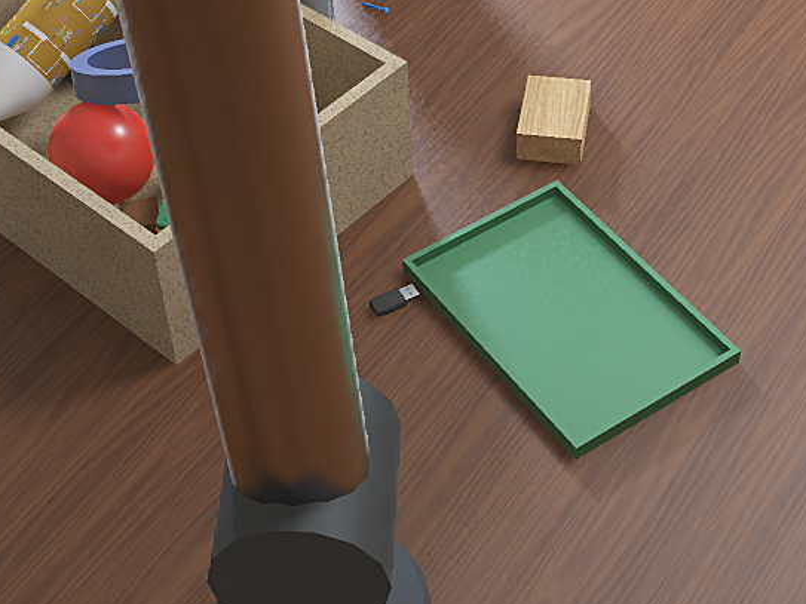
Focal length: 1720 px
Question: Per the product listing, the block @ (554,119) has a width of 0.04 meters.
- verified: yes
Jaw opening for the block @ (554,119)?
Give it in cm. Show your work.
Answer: Real span ≈ 4.0 cm (from the question)
Answer: 4.0 cm
